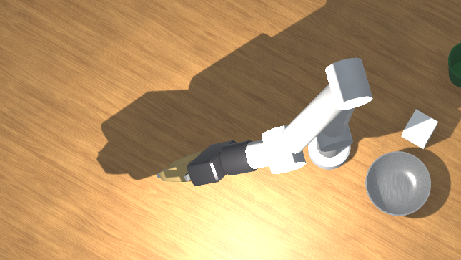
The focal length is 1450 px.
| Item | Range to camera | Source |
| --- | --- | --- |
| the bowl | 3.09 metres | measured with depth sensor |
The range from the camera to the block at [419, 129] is 3.07 metres.
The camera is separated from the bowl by 3.09 metres.
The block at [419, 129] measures 0.05 metres across.
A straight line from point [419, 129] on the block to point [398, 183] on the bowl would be 0.13 metres long.
